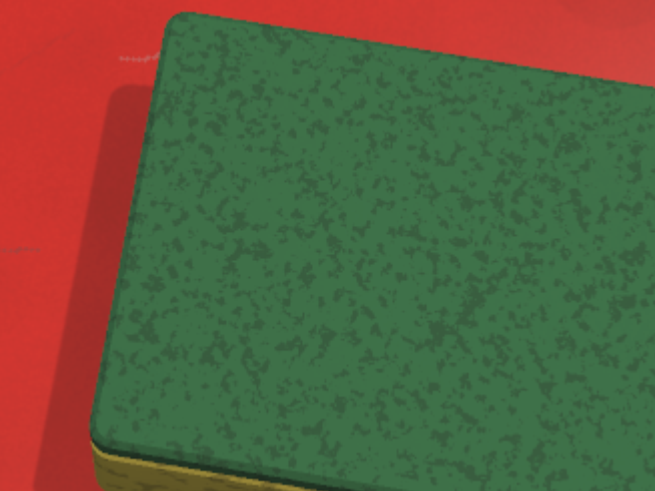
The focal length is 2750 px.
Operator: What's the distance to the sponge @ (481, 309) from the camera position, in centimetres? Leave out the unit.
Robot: 38.4
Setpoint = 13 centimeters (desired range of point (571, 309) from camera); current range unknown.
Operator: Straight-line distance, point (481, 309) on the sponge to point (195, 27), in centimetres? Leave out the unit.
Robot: 5.8
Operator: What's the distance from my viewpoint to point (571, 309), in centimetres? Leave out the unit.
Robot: 38.4
